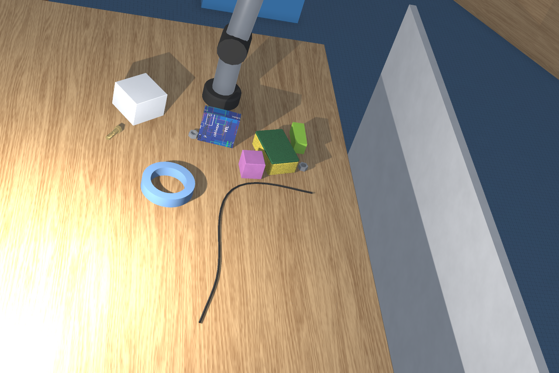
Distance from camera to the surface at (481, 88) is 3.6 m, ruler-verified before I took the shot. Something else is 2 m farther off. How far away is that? 5.6 m
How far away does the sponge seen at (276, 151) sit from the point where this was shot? about 1.9 m
